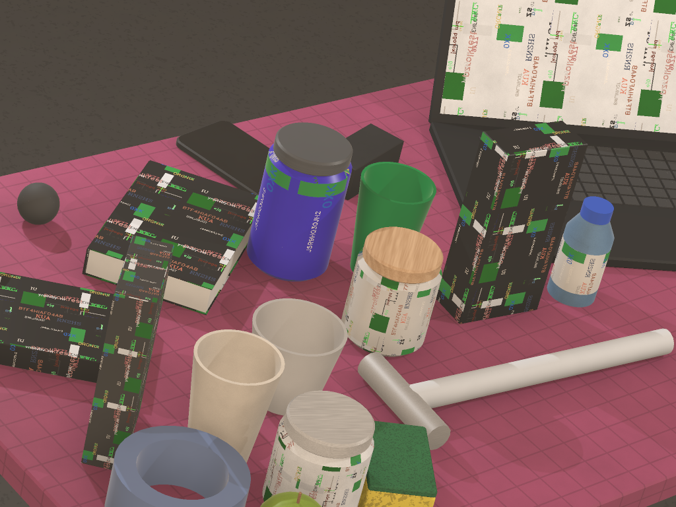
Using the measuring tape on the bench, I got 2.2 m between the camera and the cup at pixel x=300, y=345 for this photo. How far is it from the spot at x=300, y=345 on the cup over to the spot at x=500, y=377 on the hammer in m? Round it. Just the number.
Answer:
0.2
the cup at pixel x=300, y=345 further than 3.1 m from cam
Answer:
No
